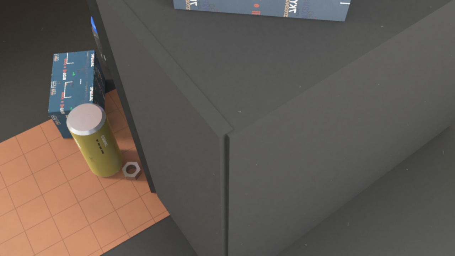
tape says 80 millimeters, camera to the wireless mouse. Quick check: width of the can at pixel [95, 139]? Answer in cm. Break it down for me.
Distance from the camera: about 64.3 cm
Edges: (79, 148), (112, 131)
Size in pixels = sqrt((112 - 79)^2 + (148 - 131)^2) = 37 px
Focal length: about 450 px
True size = distance from the camera * size in pixels / focal length = 64.3 * 37 / 450 = 5.3 cm
